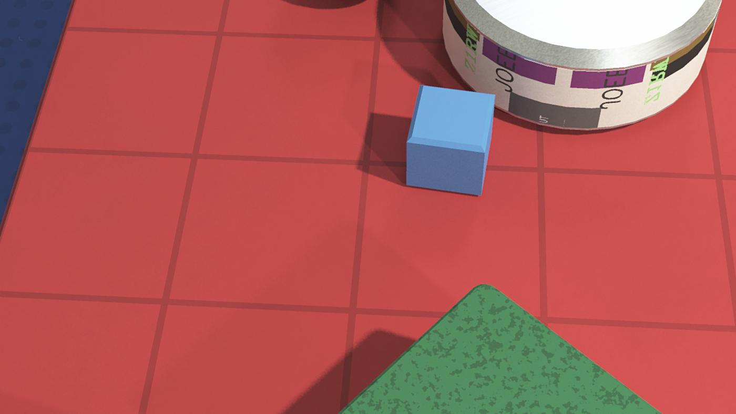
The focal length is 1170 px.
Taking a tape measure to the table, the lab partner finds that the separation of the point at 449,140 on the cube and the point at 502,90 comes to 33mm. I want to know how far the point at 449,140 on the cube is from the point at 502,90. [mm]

33

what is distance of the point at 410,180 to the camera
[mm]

341

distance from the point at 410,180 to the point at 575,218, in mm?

48

